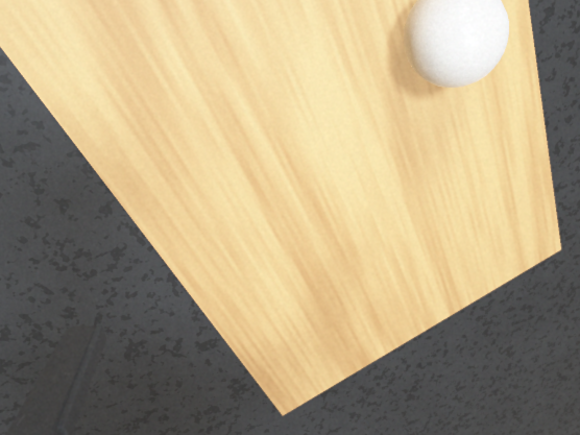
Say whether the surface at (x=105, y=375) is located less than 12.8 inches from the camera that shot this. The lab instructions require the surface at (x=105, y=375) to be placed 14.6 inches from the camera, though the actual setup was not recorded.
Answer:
yep
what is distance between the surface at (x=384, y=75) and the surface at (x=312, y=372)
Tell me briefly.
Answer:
Looks like 7.1 inches.
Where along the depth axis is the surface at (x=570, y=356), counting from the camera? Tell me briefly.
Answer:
Looks like 16.2 inches.
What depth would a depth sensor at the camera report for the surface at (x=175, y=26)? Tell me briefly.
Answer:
It's roughly 8.3 inches from the lens.
